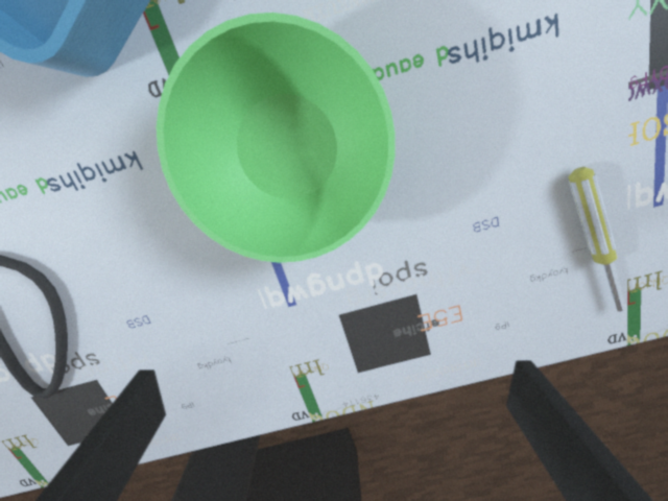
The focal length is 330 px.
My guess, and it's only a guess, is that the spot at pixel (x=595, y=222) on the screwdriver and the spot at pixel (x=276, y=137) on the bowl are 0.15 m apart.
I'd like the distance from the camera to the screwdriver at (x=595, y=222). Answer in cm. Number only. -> 18.6
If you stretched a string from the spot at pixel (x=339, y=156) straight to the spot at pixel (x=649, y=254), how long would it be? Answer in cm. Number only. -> 20.5
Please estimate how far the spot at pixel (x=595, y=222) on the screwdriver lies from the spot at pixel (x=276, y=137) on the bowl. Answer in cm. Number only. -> 18.6
